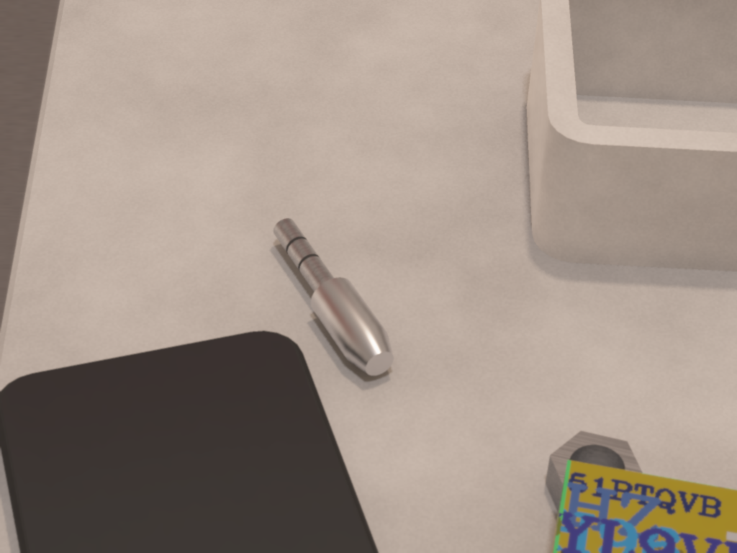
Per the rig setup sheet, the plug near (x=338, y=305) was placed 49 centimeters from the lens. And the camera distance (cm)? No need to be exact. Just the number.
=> 49
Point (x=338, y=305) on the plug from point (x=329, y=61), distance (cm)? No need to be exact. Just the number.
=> 14
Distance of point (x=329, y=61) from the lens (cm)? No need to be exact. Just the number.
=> 60
